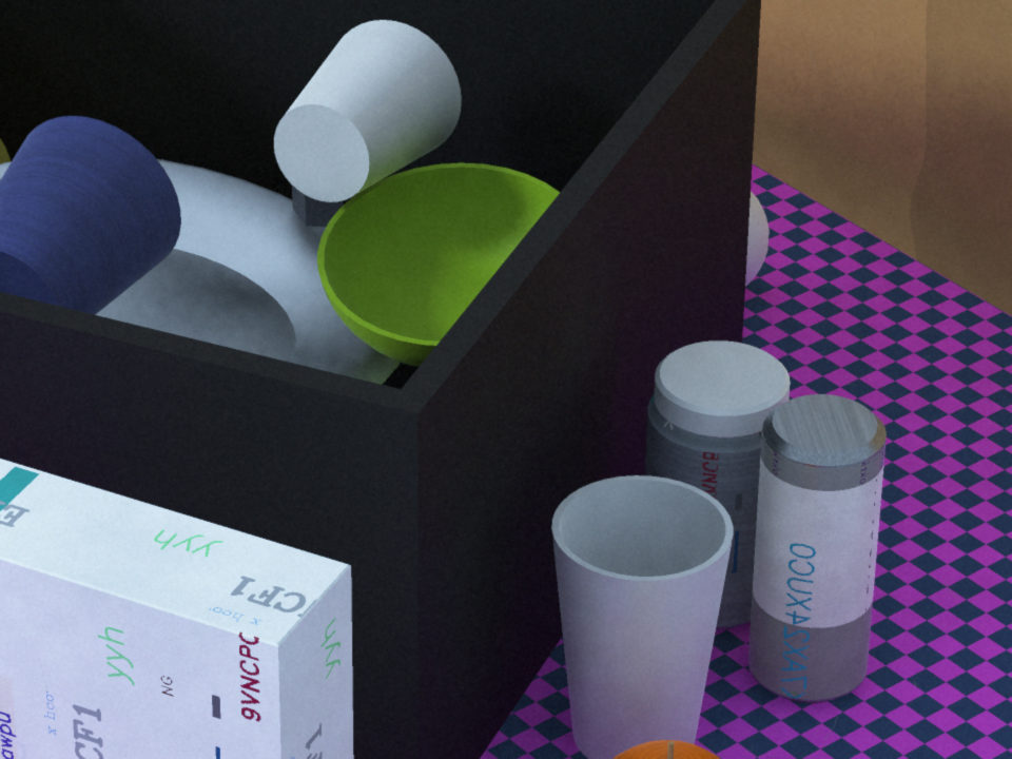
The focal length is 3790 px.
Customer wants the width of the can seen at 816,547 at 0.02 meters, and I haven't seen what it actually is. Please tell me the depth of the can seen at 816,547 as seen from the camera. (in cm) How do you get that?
Physical size ≈ 5.2 cm
Edges: (755, 544), (876, 553)
Apparent size = √((876 - 755)² + (553 - 544)²) = 121 px
Distance from the camera = focal length × physical size / apparent size = 3790 × 5.2 / 121 = 162.9 cm
